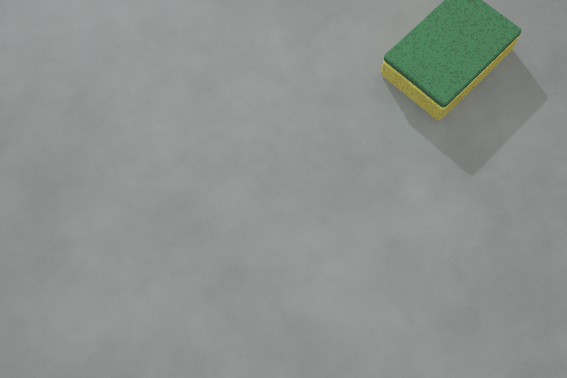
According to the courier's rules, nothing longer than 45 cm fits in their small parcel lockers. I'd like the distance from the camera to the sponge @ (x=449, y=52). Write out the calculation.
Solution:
Real span ≈ 9.2 cm
Edges: (405, 94), (493, 8)
Span in pixels = √((493 − 405)² + (94 − 8)²) = 123 px
Focal length ≈ 760 px
Distance = focal length × real span / span in pixels = 760 × 9.2 / 123 = 56.8 cm
